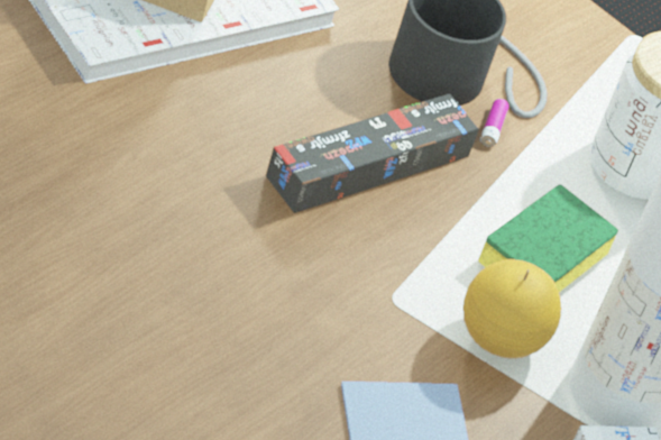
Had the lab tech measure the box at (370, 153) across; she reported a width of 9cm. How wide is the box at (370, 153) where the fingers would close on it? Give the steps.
Real size ~ 9.0 cm (from the question)
So the width is 9.0 cm.
